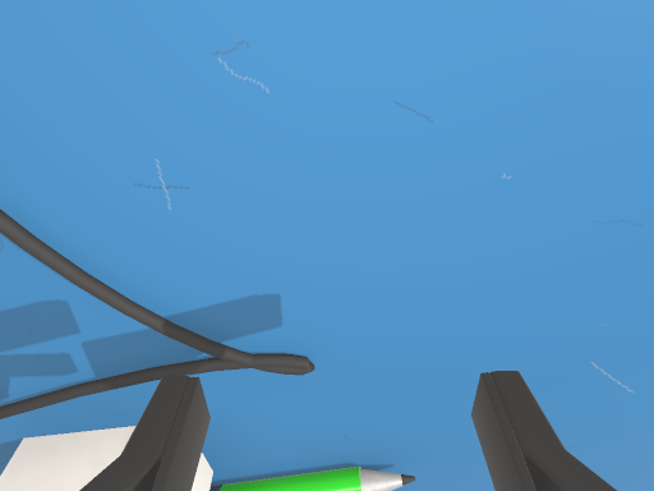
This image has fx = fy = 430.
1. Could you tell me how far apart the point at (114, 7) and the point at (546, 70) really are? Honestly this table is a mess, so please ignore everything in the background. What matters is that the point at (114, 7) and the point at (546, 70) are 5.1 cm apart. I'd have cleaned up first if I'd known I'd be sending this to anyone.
5.1 cm
